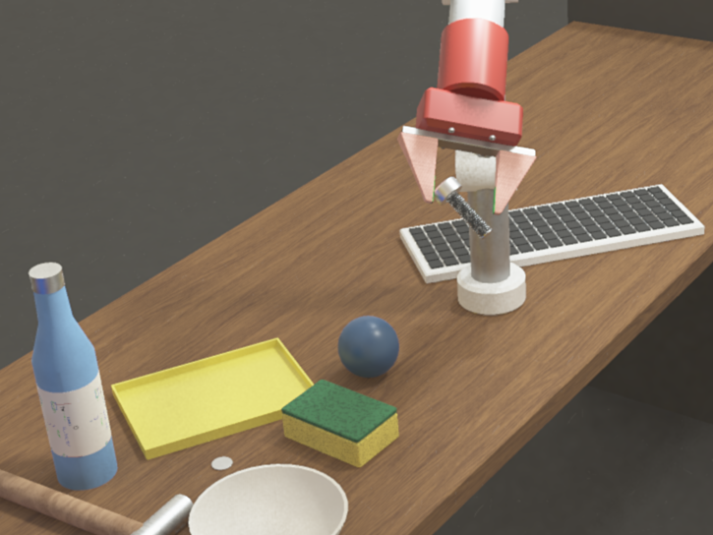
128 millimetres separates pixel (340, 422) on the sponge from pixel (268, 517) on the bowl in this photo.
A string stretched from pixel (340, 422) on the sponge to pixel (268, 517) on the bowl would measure 128 millimetres.
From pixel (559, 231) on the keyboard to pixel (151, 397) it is 559 millimetres.
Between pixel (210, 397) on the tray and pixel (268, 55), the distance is 3322 millimetres.
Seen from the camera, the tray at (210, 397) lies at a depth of 1515 millimetres.
